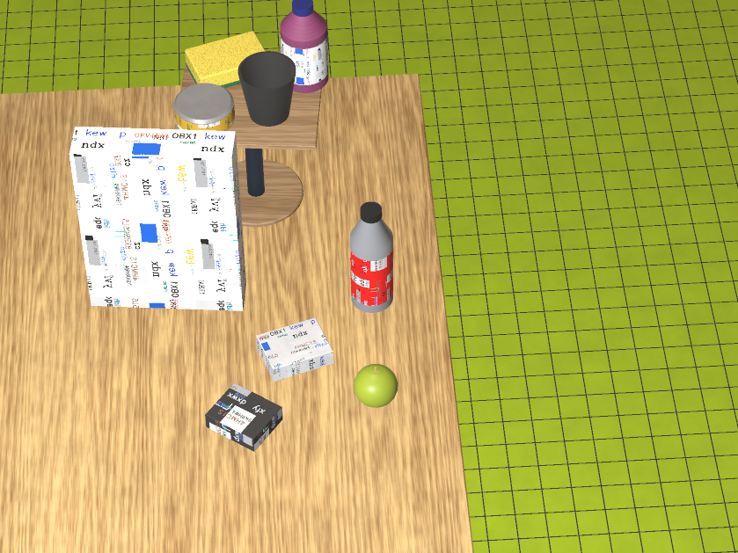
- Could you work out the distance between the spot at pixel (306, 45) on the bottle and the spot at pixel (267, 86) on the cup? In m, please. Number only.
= 0.09
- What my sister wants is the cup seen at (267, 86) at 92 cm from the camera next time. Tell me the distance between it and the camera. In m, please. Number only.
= 3.27
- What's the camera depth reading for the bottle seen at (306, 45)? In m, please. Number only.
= 3.23
